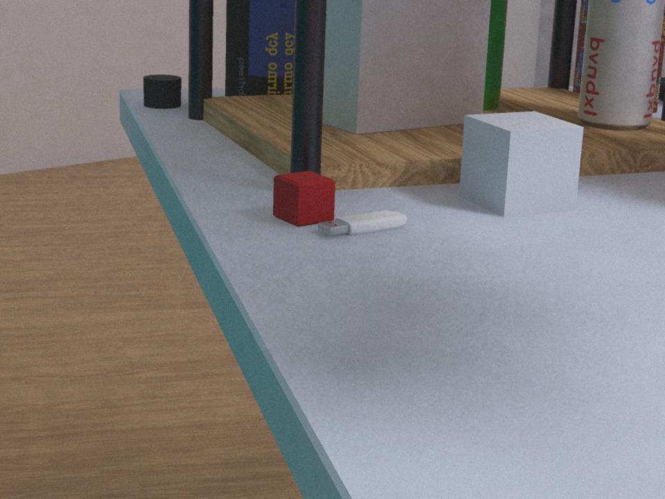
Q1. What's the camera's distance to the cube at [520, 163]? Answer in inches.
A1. 28.5 in

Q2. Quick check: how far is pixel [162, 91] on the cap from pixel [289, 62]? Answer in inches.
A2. 4.1 in

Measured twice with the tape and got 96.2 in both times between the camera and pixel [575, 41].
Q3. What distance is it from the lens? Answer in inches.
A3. 96.2 in

